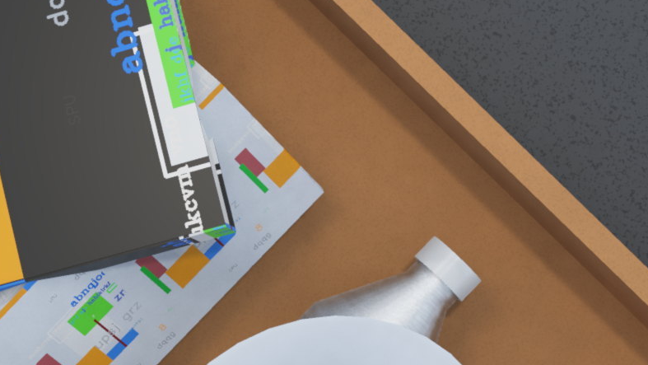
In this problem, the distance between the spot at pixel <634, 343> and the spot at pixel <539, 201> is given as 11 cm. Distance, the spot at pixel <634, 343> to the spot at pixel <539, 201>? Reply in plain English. I get 11 cm.
